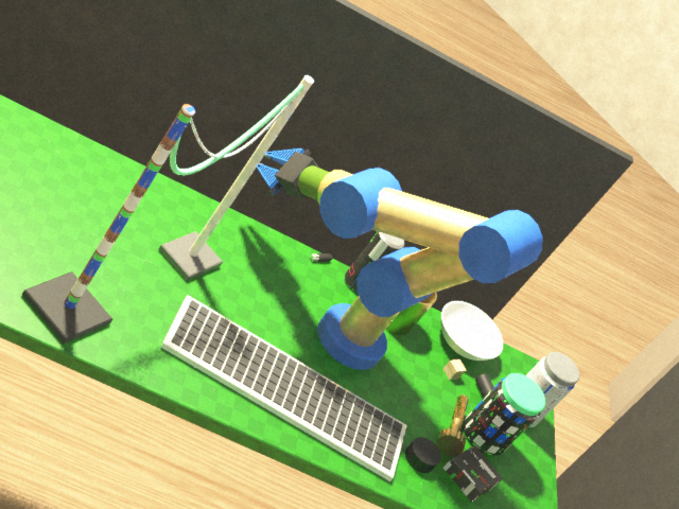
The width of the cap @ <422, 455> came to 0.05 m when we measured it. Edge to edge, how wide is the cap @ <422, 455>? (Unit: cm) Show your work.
True size = 5.0 cm (given)
No estimate is needed, so the answer is 5.0 cm.
